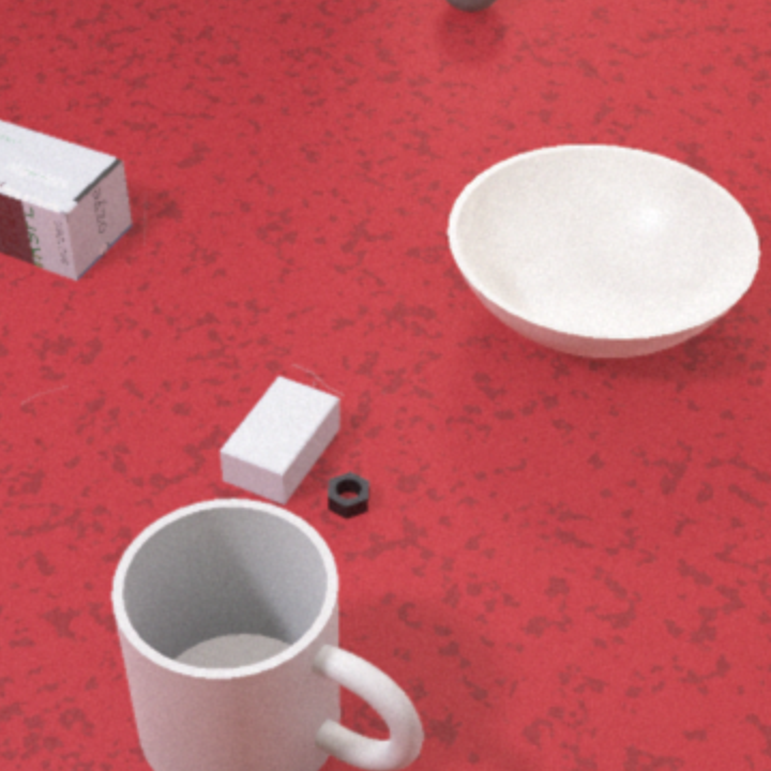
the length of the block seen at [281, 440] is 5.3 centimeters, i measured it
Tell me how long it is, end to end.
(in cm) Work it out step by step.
True size ≈ 5.3 cm (given)
No estimate is needed, so the answer is 5.3 cm.
